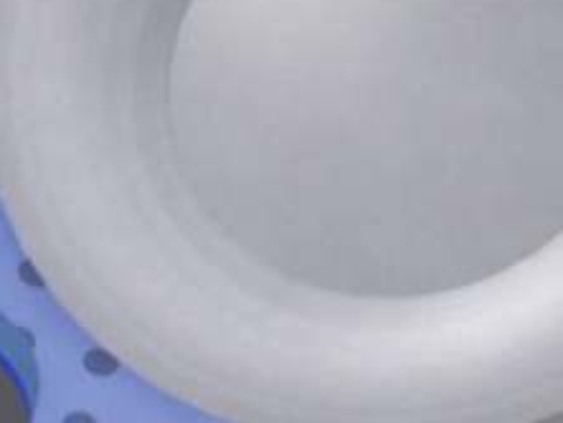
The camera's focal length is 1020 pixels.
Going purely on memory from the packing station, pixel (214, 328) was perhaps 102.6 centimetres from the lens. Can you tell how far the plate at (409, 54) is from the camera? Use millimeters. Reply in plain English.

Roughly 249 mm from the viewpoint.

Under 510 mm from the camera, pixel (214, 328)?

yes

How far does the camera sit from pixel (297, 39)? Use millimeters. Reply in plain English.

Roughly 246 mm from the viewpoint.

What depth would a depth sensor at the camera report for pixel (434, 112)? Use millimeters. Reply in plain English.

The depth is 257 mm.

